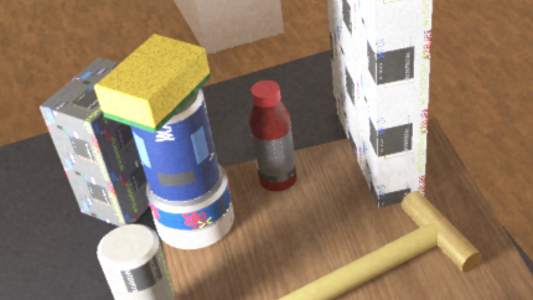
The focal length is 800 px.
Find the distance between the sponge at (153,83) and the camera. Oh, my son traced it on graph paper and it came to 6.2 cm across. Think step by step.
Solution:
Physical size = 6.2 cm (as stated)
Opposite edges: (129, 57), (180, 108)
Apparent size = sqrt((180 - 129)**2 + (108 - 57)**2) = 72 px
Depth = focal length * physical size / apparent size = 800 * 6.2 / 72 = 68.9 cm
